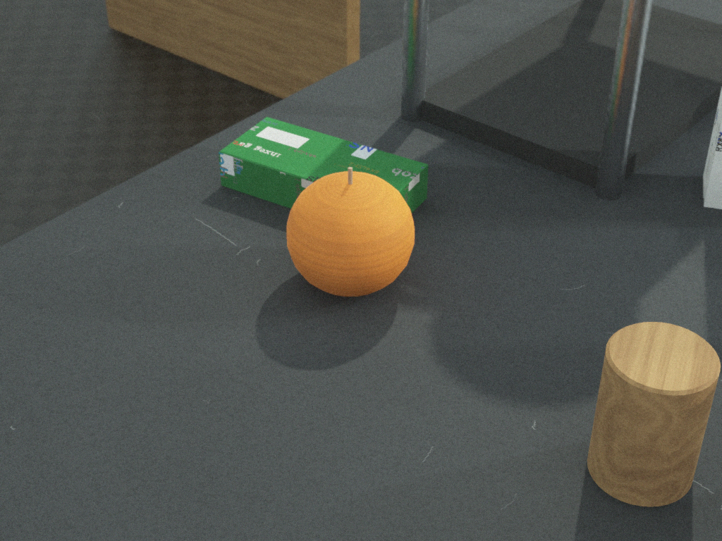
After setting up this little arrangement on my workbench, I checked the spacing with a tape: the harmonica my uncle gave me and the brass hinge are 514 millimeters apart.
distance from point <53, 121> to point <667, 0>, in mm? roughly 1683 millimeters
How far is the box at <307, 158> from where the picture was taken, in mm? roughly 748 millimeters
